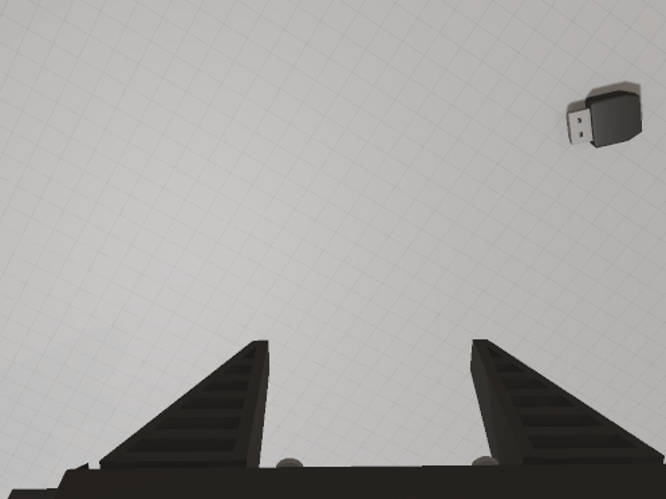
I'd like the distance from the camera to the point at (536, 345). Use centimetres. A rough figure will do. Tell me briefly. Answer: The distance between the lens and the point at (536, 345) is 36 cm.
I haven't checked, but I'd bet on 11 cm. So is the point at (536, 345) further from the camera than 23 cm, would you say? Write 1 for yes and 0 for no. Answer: 1
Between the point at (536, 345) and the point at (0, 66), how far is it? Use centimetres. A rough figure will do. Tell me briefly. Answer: The distance from the point at (0, 66) to the point at (536, 345) is 27 cm.
